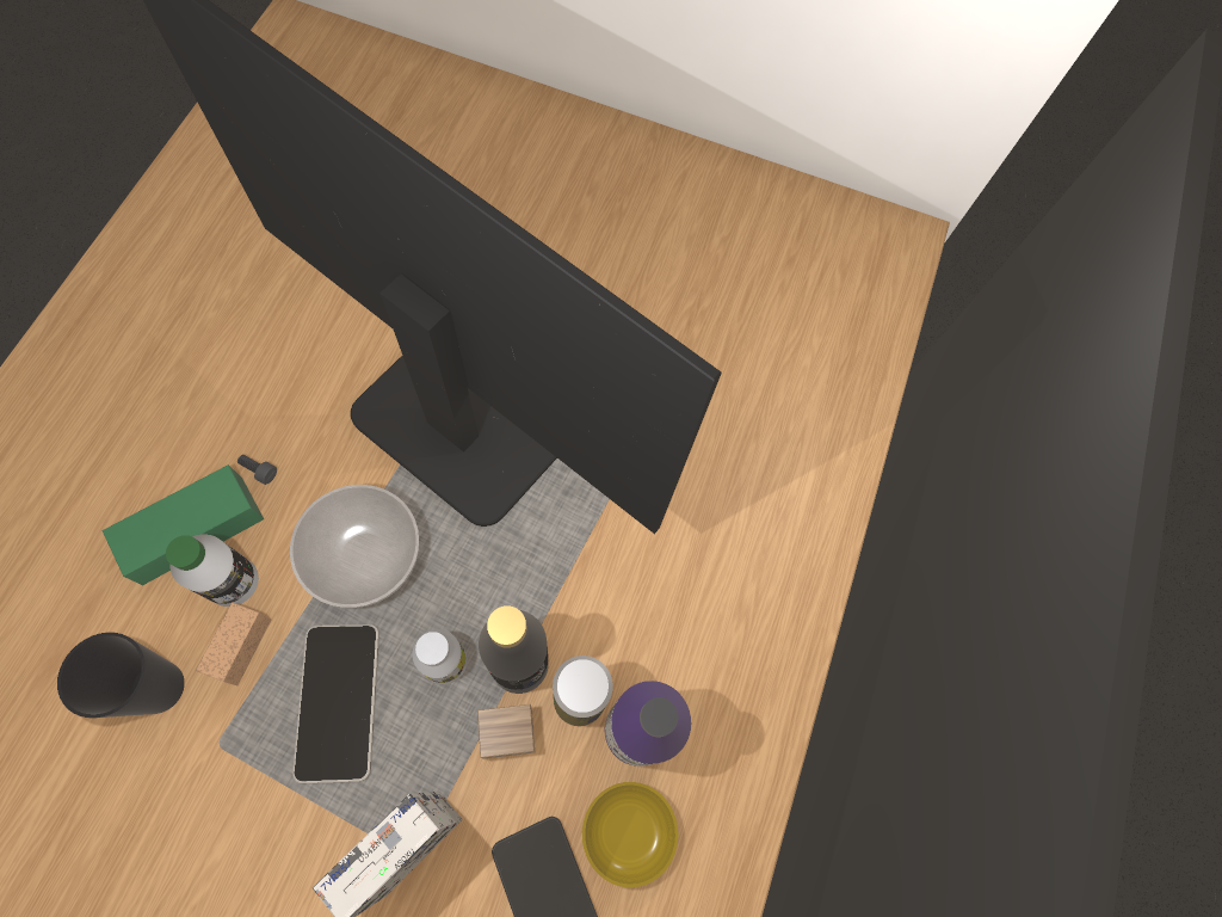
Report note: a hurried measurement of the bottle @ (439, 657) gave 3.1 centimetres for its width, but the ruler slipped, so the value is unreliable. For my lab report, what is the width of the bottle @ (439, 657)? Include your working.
Distance ~ 78.5 cm
Opposite edges: (423, 674), (456, 640)
Span in the image = sqrt((456 - 423)**2 + (674 - 640)**2) = 47 px
Focal length ~ 830 px
Actual span = distance * span in the image / focal length = 78.5 * 47 / 830 = 4.4 cm
